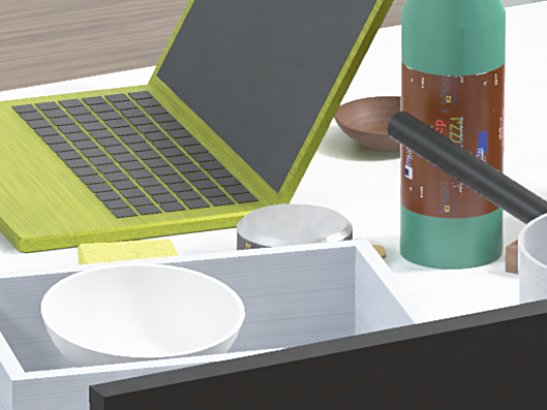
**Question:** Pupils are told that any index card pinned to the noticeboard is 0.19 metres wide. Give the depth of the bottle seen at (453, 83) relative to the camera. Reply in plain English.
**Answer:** Approximately 4.61 metres.

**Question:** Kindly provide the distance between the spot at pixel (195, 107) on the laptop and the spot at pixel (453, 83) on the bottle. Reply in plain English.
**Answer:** My estimate is 0.37 metres.

